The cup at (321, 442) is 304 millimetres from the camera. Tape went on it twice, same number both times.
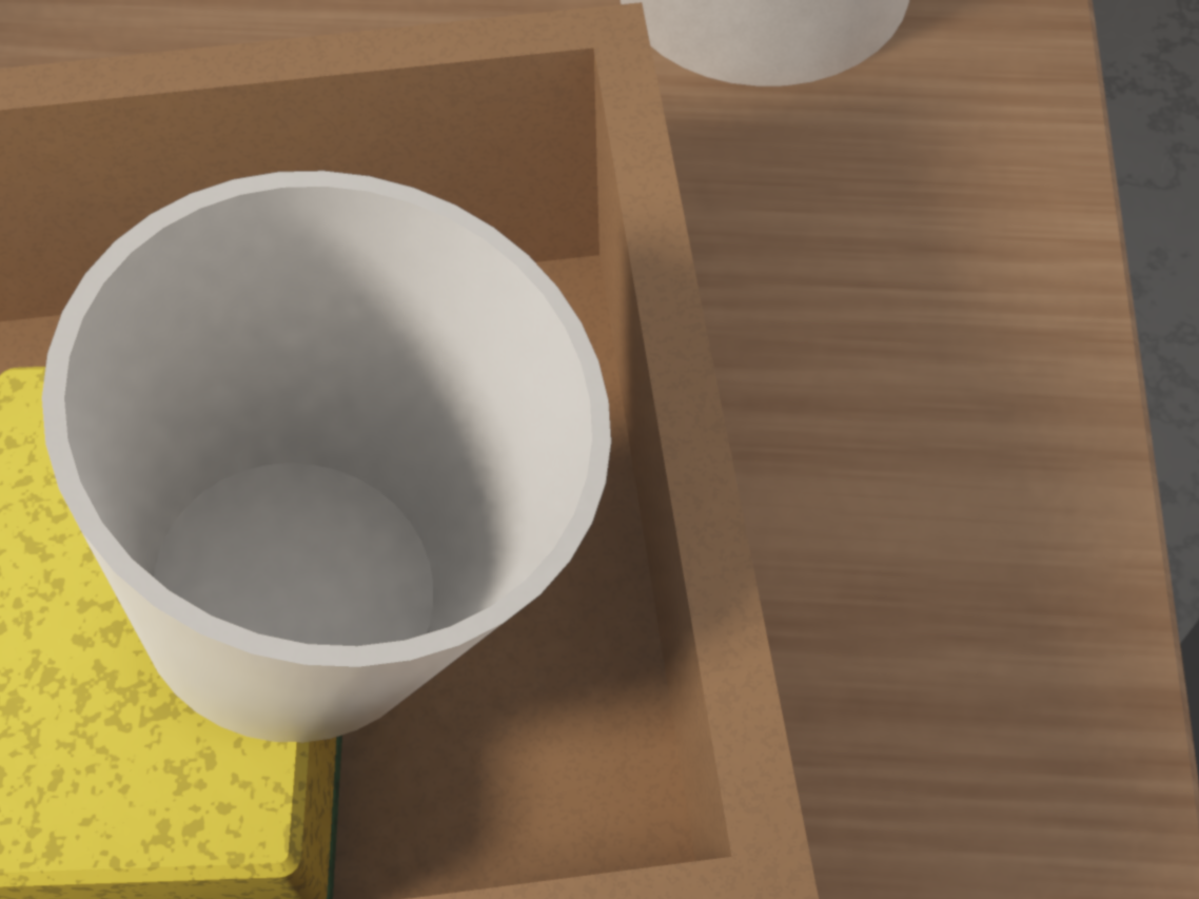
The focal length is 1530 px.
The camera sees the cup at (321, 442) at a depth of 304 millimetres.
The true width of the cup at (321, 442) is 85 millimetres.
